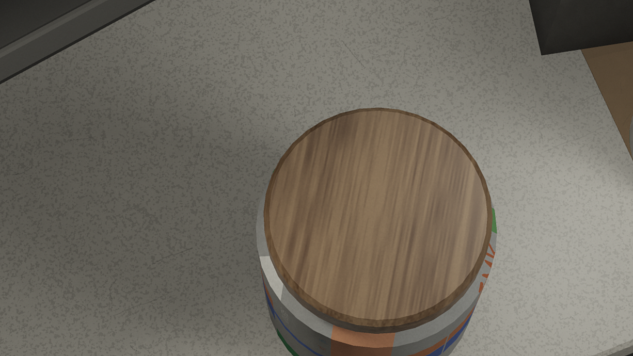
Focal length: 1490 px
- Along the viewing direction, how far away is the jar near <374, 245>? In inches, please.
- approximately 19.9in
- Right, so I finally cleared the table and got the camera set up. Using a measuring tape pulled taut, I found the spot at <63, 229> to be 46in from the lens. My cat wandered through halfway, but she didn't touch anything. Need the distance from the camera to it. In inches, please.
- 46in
